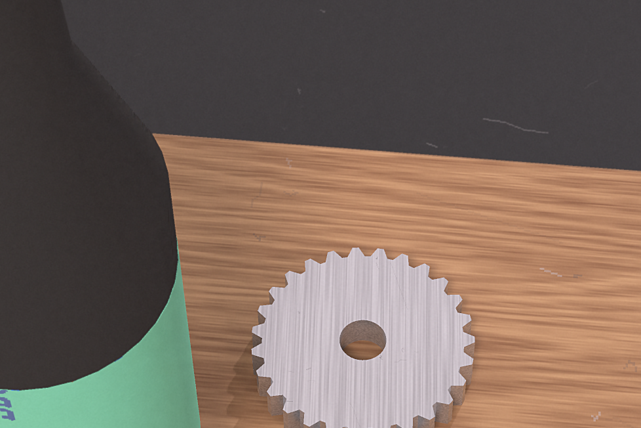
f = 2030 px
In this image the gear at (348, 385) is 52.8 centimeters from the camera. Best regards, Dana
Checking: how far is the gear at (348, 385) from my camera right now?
52.8 centimeters
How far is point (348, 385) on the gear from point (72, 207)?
16.8 centimeters
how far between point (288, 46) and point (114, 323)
104.2 centimeters
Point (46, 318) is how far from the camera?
38.5 centimeters
